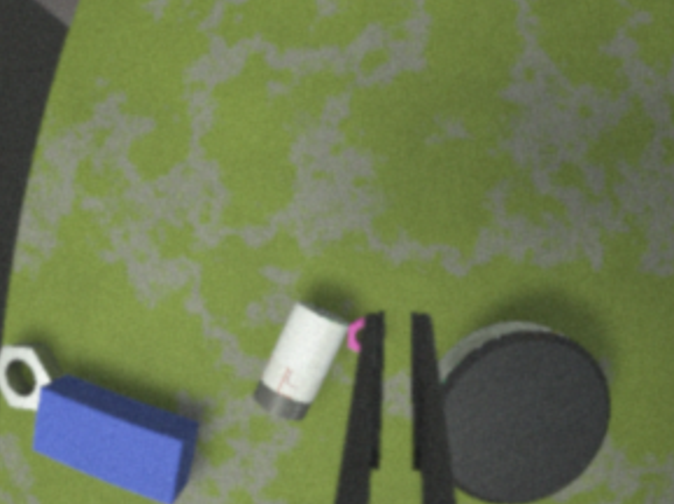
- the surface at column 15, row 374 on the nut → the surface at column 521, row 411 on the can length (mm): 253
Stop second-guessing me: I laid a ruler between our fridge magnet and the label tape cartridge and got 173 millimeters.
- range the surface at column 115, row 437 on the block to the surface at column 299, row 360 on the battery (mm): 96
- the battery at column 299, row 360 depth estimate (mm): 242
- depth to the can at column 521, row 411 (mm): 230
